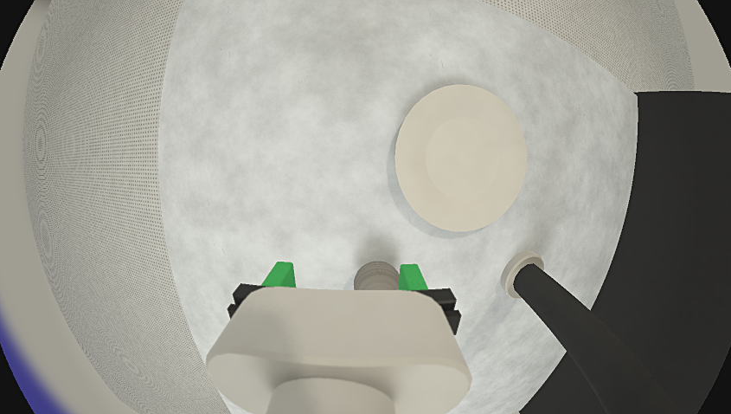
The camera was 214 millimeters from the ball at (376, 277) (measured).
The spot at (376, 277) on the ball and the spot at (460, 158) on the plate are 141 millimeters apart.
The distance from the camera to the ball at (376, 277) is 214 millimeters.
